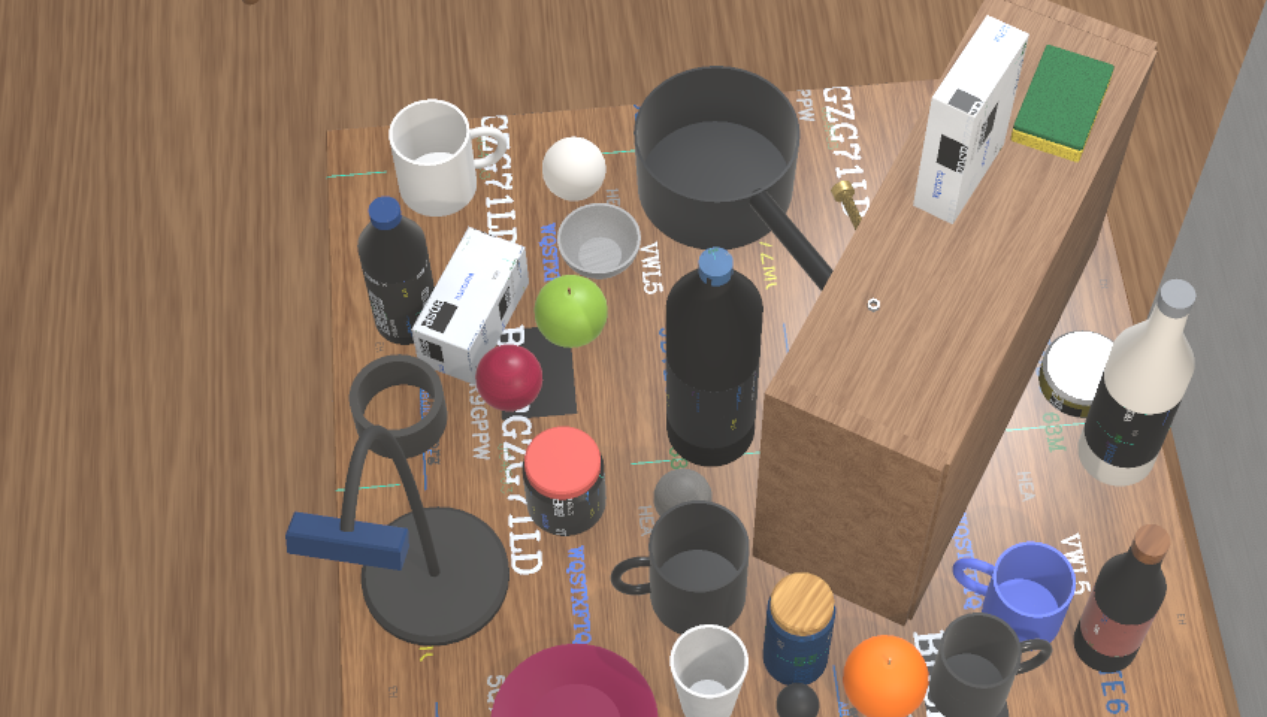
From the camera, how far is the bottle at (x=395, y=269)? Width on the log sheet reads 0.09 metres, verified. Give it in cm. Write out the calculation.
True size = 9.0 cm (given)
Opposite edges: (365, 277), (429, 263)
Apparent size = sqrt((429 - 365)**2 + (277 - 263)**2) = 66 px
Focal length ~ 2170 px
Depth = focal length * true size / apparent size = 2170 * 9.0 / 66 = 295.9 cm
